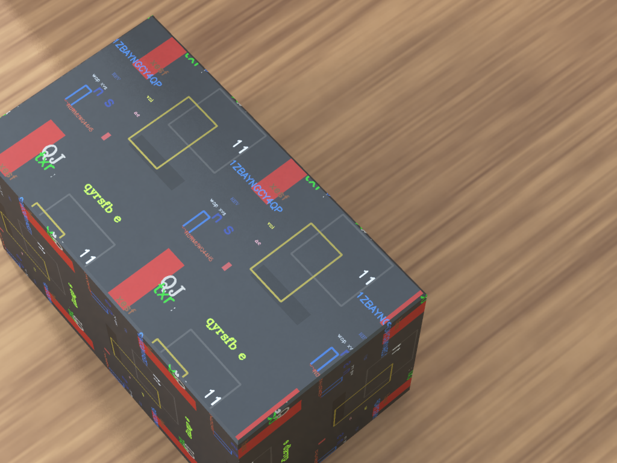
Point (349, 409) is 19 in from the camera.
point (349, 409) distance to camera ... 19 in
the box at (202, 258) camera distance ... 18 in
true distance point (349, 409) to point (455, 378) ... 2 in
